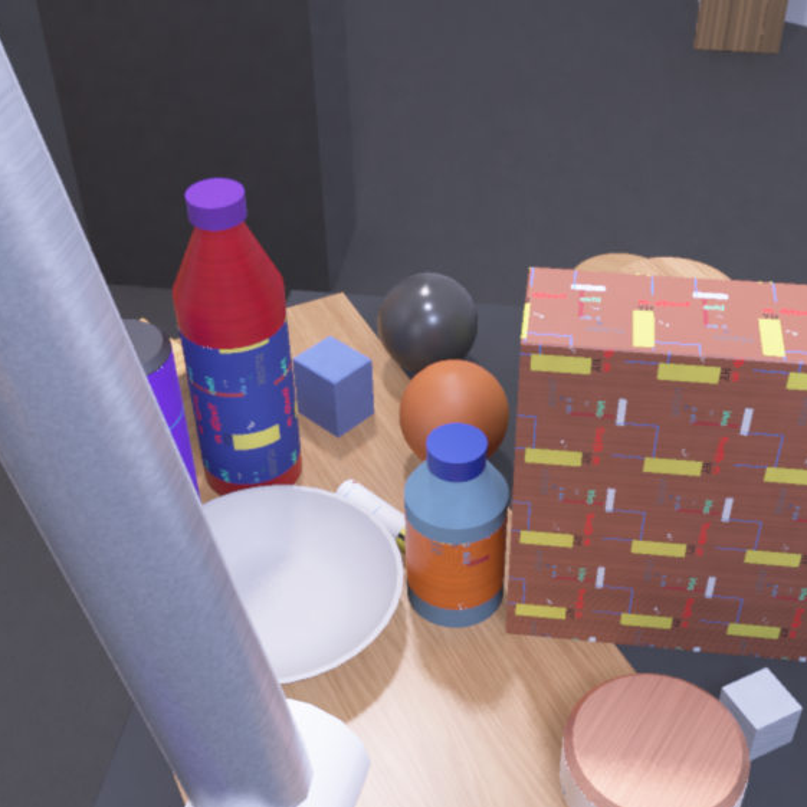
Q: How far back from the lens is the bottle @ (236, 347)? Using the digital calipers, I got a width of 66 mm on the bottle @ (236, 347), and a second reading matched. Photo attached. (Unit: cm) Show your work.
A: True size = 6.6 cm (as stated)
Edge pixels: (182, 342), (286, 327)
Apparent size = √((286 − 182)² + (342 − 327)²) = 105 px
Focal length ≈ 1200 px
Depth = focal length × true size ÷ apparent size = 1200 × 6.6 ÷ 105 = 75.4 cm
